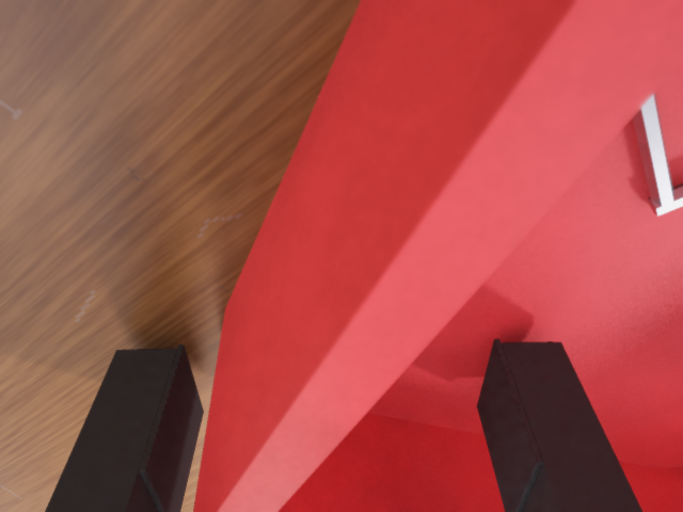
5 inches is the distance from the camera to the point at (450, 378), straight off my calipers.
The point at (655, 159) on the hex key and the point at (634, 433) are 4 inches apart.
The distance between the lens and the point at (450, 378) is 5 inches.
